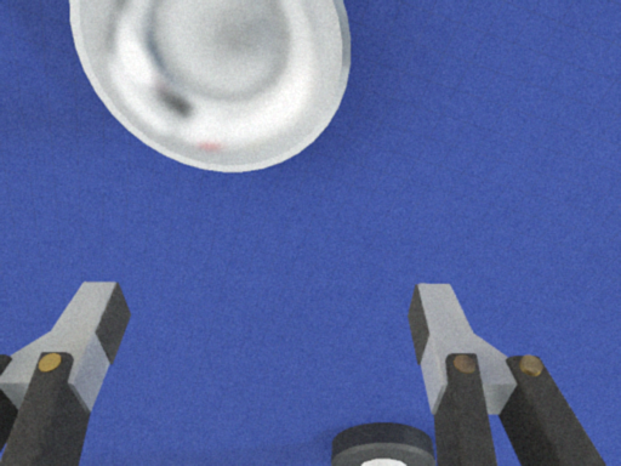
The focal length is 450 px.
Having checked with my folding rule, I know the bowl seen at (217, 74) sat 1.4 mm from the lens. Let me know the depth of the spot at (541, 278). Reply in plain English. 255 mm, roughly.
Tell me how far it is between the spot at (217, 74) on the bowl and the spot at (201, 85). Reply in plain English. The distance is about 9 mm.
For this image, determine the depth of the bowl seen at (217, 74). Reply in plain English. That 1.4 mm doesn't fit this picture. I'd estimate 181 mm.
